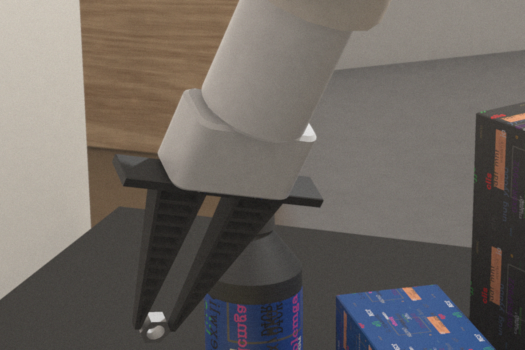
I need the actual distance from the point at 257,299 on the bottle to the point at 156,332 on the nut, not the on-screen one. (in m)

0.137

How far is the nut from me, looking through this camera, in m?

0.91

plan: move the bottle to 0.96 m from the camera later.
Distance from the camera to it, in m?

1.032

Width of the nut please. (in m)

0.016

